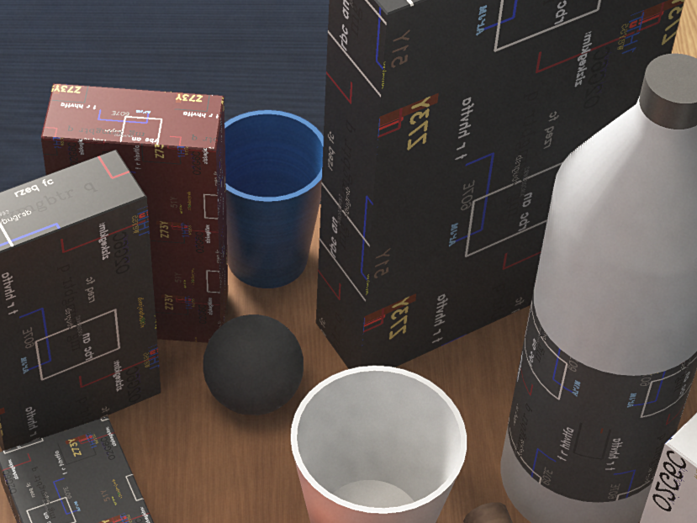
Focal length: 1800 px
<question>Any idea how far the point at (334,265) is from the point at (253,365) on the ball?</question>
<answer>~7.2 centimeters</answer>
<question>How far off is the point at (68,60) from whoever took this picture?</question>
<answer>~146.3 centimeters</answer>
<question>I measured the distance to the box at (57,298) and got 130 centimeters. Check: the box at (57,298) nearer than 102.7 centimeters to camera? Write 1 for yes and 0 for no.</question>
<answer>0</answer>
